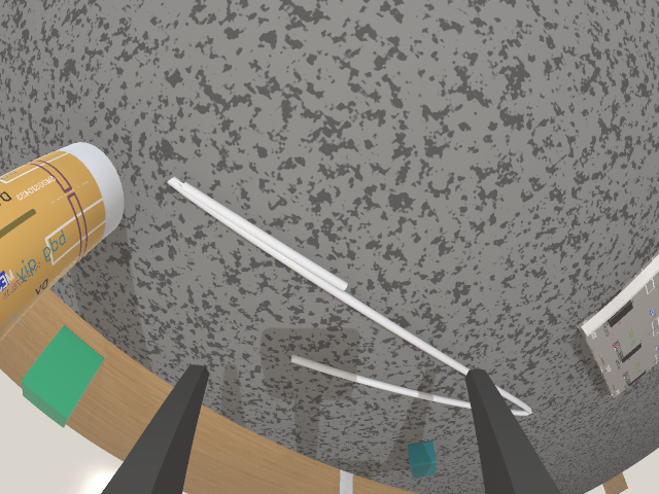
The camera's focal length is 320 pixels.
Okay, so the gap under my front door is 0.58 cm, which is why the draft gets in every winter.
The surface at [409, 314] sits 15.1 cm from the camera.
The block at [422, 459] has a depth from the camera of 20.5 cm.
